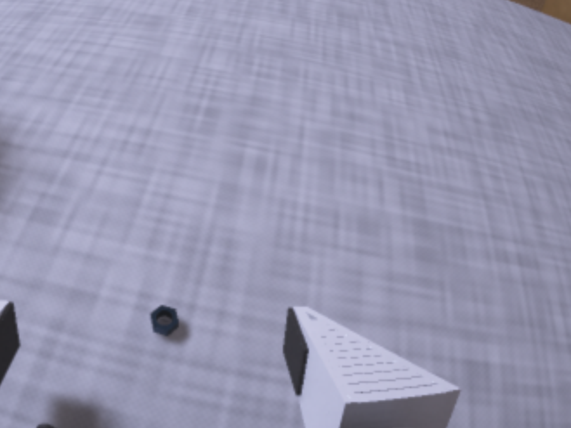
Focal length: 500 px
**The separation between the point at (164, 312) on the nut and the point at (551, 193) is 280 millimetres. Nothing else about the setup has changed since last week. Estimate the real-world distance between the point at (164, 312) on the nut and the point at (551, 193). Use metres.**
0.28 m

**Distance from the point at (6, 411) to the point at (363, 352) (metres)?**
0.142 m

